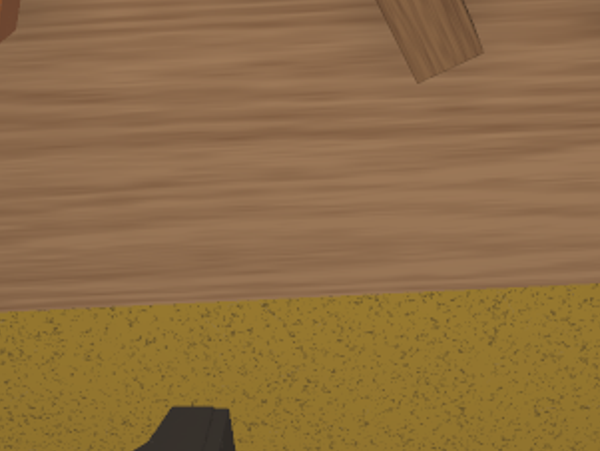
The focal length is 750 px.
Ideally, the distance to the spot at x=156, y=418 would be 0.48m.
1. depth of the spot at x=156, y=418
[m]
0.5
